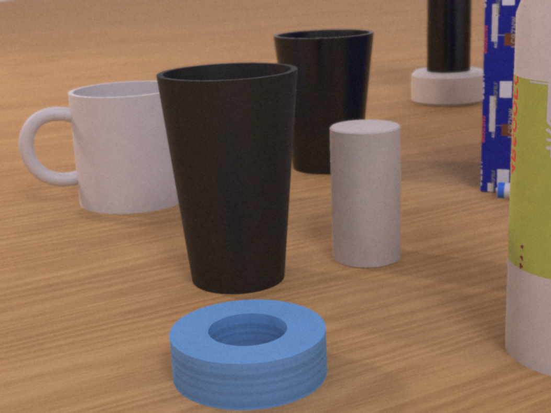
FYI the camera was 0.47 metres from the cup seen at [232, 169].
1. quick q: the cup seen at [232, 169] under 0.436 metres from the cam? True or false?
false
